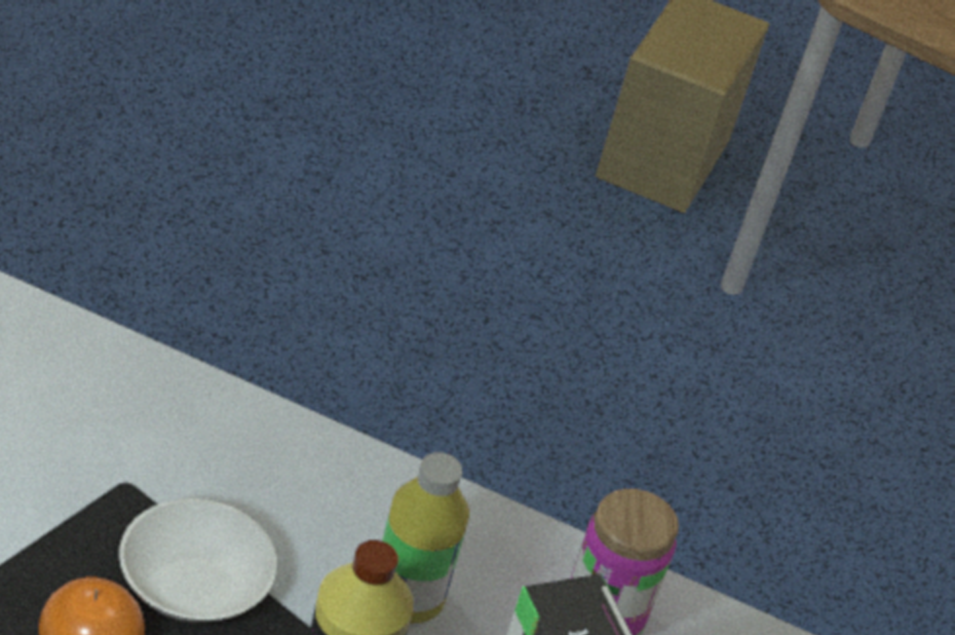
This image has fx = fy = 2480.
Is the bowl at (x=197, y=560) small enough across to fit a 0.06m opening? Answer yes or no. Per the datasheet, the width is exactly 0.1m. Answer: No.
